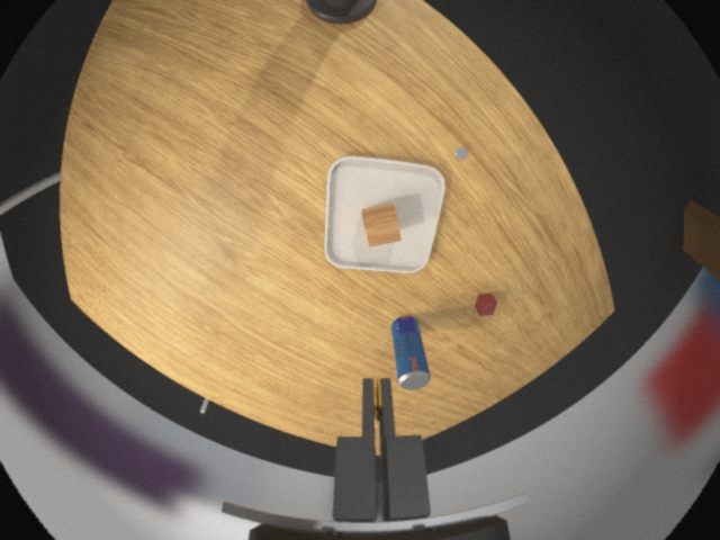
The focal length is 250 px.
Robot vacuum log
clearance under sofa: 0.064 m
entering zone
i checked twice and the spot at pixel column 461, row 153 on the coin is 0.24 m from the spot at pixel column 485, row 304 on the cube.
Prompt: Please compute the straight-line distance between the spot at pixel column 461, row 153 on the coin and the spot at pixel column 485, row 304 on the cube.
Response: 0.24 m

